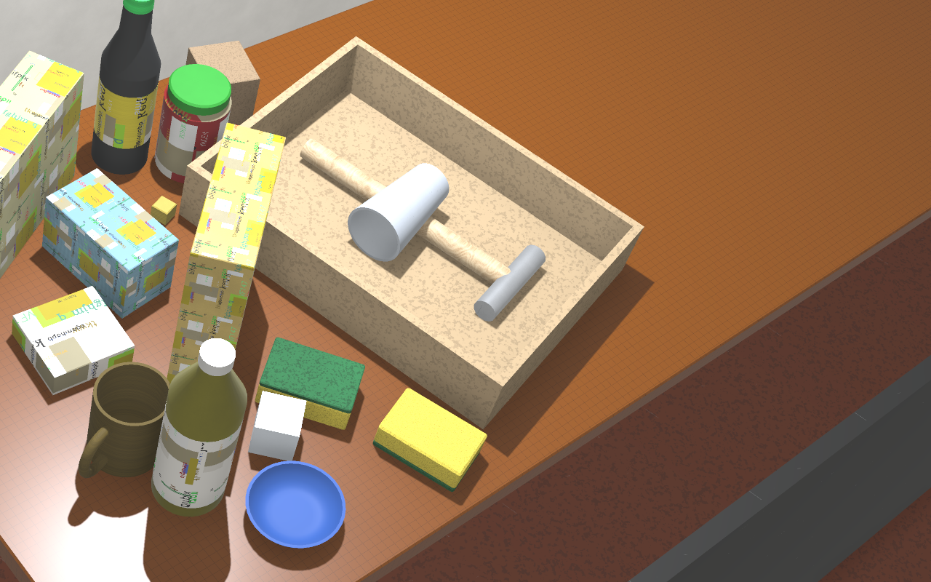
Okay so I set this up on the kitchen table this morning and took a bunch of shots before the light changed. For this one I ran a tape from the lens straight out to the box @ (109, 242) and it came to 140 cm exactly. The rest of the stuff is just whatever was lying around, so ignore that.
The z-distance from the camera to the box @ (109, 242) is 140 cm.
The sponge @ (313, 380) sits 141 cm from the camera.
